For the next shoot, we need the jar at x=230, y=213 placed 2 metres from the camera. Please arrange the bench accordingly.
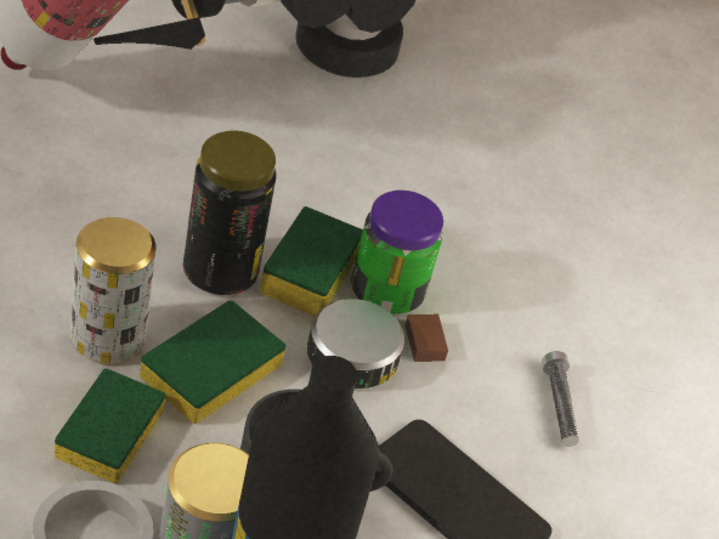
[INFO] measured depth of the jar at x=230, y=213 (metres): 1.441
